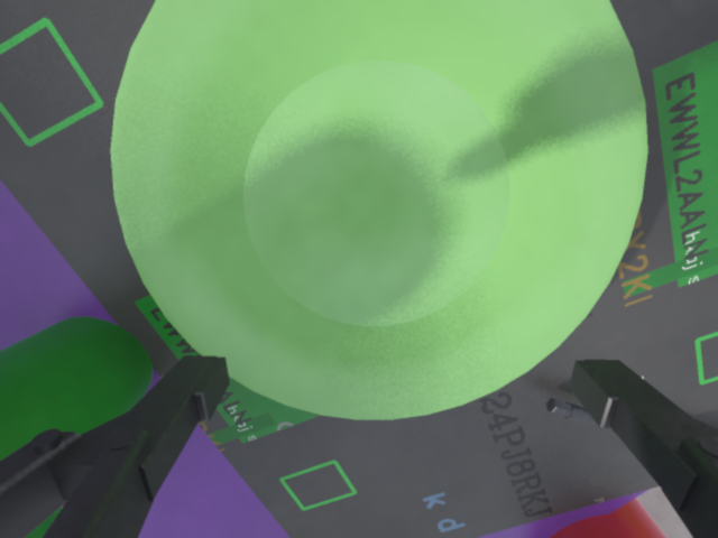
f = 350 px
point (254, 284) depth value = 16.3 centimetres
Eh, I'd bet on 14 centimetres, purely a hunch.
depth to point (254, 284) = 16.3 centimetres
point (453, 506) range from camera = 23 centimetres
